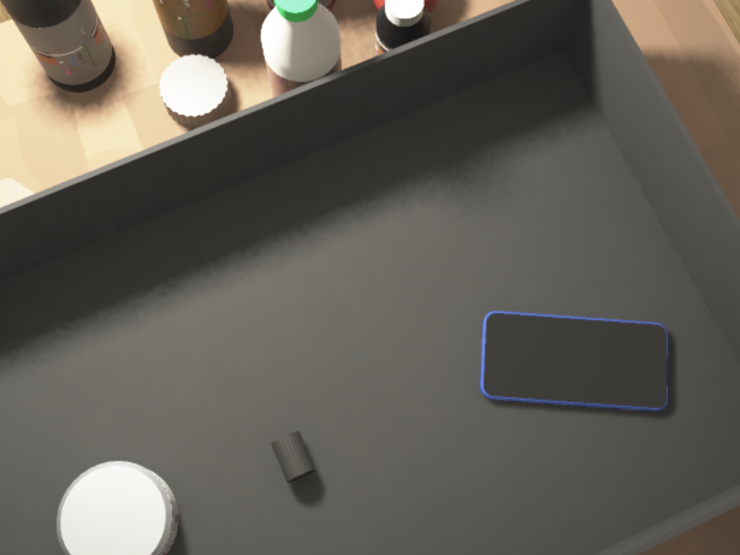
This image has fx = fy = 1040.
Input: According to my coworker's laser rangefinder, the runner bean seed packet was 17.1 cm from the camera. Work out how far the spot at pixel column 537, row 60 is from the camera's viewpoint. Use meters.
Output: 0.907 m
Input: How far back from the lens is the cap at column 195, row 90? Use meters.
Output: 0.872 m
